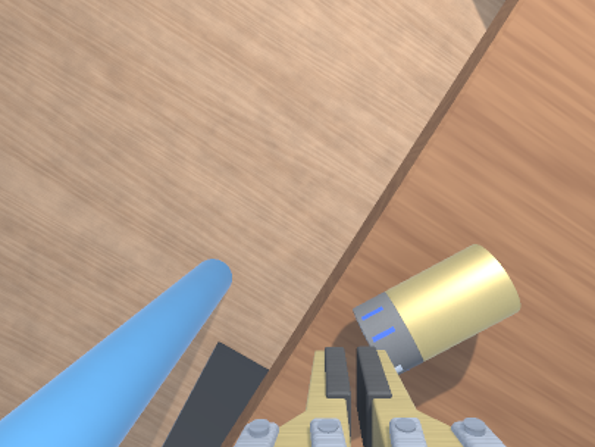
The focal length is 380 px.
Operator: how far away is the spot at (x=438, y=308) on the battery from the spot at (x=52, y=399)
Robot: Approximately 33.4 cm
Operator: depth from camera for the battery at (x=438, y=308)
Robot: Approximately 14.6 cm
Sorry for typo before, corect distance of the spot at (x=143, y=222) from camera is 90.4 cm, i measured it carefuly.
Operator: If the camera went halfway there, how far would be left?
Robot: 45.2 cm
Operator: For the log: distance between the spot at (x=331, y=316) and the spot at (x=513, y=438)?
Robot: Approximately 11.3 cm
